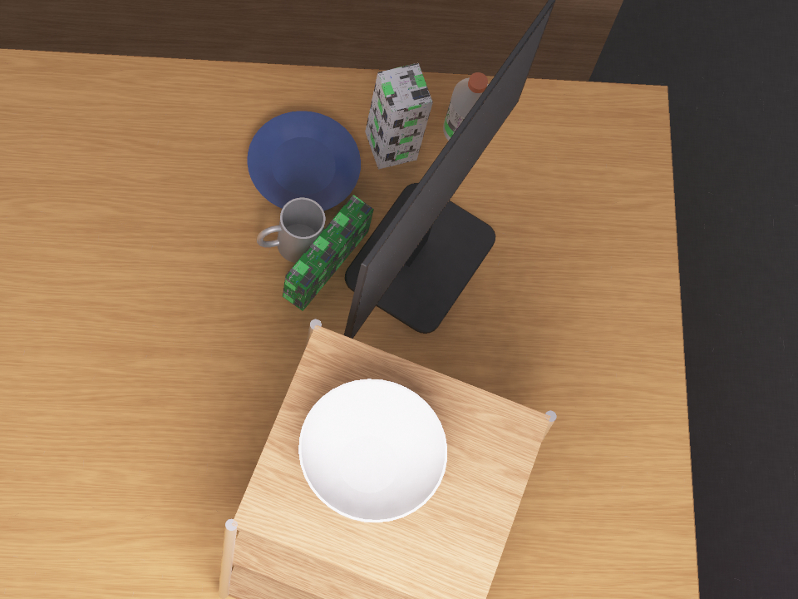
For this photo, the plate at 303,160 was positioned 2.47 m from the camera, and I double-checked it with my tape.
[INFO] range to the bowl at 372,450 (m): 1.99
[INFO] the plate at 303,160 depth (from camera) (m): 2.47
